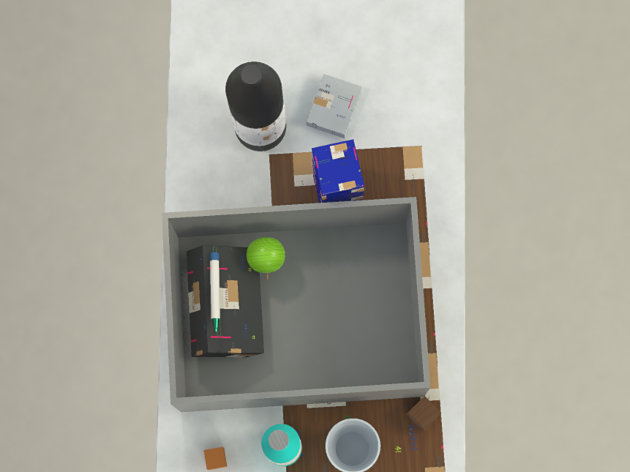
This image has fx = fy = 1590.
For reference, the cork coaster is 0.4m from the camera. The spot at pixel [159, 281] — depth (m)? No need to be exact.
I'd say 3.5m.
